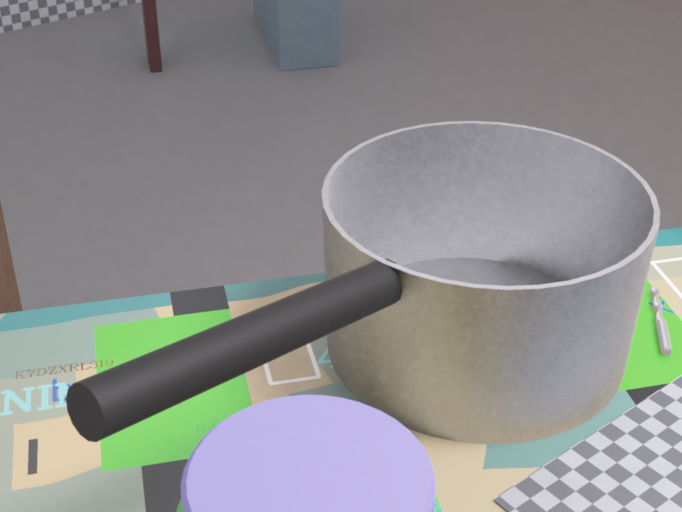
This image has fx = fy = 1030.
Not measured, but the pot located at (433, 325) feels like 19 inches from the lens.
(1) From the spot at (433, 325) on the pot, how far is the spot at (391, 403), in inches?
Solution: 2.4
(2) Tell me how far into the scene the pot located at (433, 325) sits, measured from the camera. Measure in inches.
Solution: 18.7
